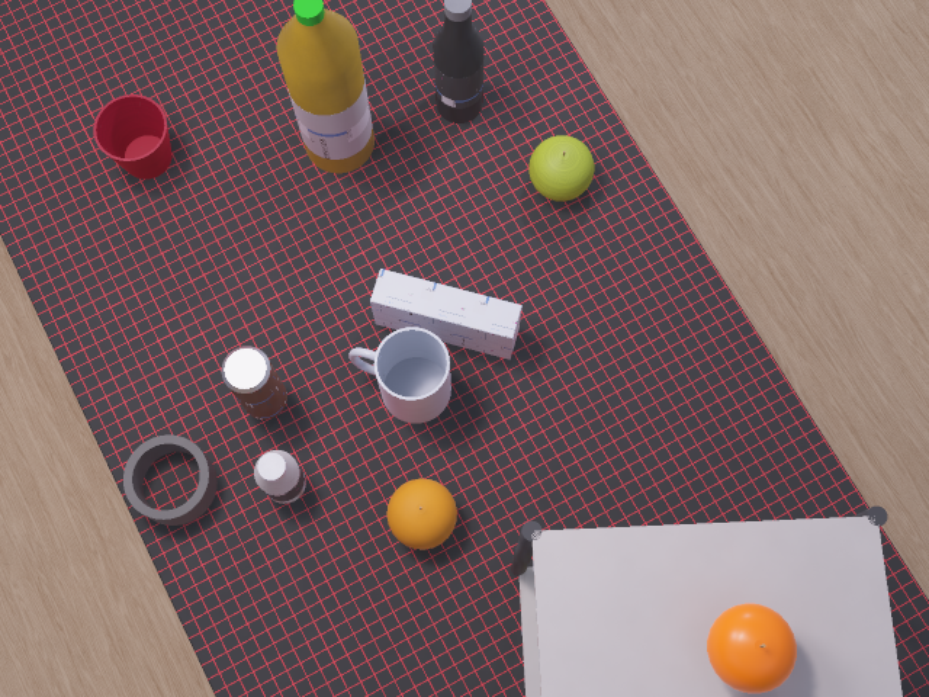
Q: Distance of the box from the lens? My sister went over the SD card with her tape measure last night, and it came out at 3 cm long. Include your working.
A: True size ~ 17.0 cm
Opposite edges: (372, 294), (516, 332)
Apparent size = sqrt((516 - 372)**2 + (332 - 294)**2) = 149 px
Focal length ~ 1210 px
Depth = focal length * true size / apparent size = 1210 * 17.0 / 149 = 138.1 cm
